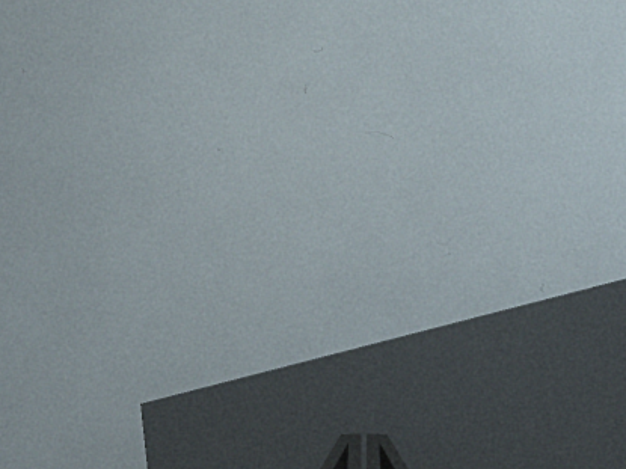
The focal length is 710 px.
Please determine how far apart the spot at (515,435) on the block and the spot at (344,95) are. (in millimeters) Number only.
117
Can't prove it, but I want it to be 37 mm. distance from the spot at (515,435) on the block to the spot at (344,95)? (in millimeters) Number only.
117
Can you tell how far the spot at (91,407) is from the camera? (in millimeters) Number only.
189
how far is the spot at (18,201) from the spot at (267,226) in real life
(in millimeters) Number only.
77
